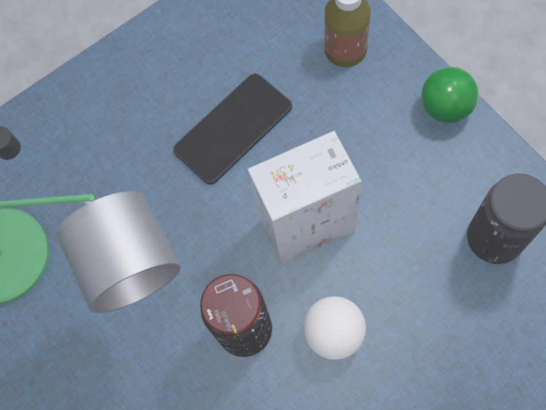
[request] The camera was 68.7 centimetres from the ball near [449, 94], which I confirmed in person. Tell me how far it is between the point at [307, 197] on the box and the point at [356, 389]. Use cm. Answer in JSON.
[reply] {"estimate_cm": 19.2}
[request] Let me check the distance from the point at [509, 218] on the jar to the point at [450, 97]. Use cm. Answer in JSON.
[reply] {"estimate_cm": 15}
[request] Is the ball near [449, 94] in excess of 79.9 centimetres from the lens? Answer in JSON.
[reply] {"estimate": false}
